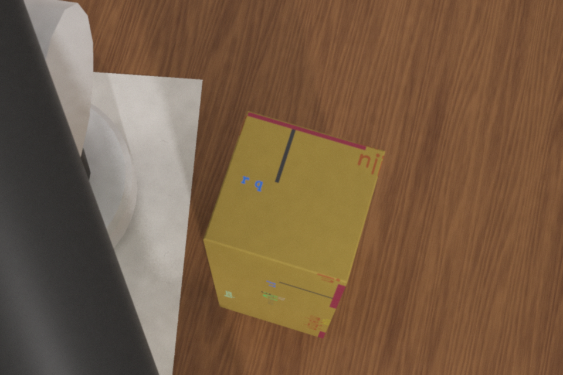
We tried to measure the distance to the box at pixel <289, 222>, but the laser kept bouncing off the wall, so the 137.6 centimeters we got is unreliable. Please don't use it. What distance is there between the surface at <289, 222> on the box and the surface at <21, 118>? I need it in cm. 16.3 centimeters
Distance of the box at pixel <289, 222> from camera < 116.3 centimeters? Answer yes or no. Yes
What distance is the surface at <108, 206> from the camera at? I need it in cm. 62 centimeters
